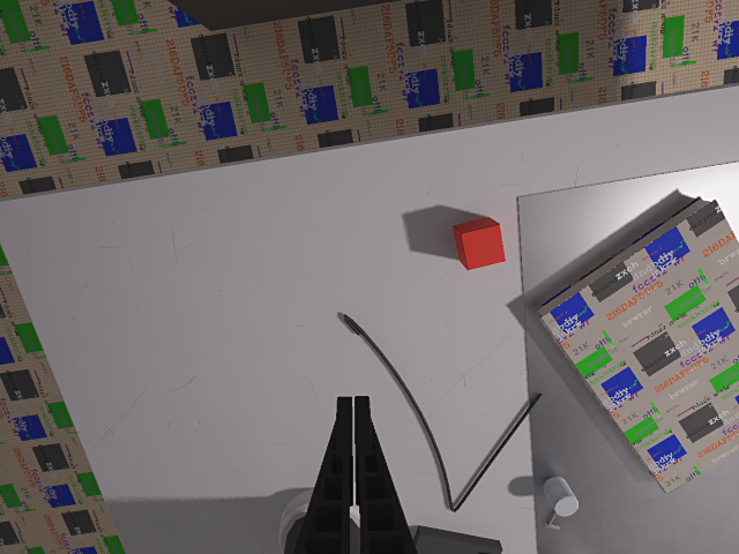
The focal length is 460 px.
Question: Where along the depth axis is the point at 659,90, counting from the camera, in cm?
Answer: It's roughly 118.4 cm from the lens.

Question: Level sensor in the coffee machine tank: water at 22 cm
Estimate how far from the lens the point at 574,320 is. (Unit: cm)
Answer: I'd say 38.3 cm.

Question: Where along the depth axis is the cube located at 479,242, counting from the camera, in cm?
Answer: About 34.9 cm.

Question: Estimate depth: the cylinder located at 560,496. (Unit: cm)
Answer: About 42.9 cm from the camera.

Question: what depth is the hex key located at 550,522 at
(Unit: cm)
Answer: About 46.5 cm.

